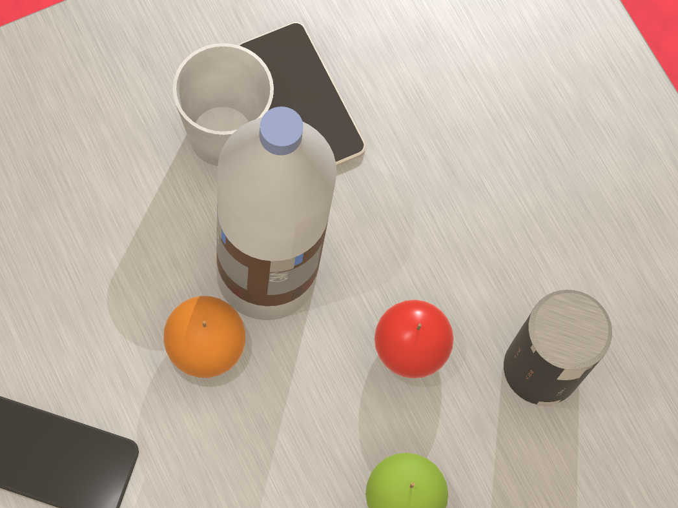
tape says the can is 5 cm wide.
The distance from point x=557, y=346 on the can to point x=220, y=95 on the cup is 30.5 cm.
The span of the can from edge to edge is 5 cm.
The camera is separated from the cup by 112 cm.
